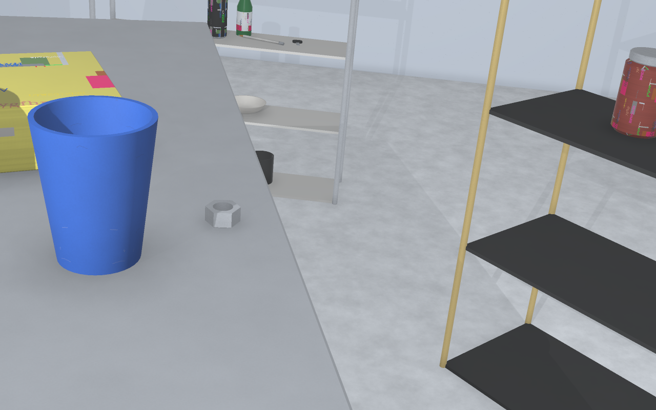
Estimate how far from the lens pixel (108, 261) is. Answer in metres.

0.45

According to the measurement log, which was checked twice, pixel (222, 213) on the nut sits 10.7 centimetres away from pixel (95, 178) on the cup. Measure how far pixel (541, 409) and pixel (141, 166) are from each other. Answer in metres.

1.327

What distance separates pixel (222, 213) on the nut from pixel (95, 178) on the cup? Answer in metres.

0.107

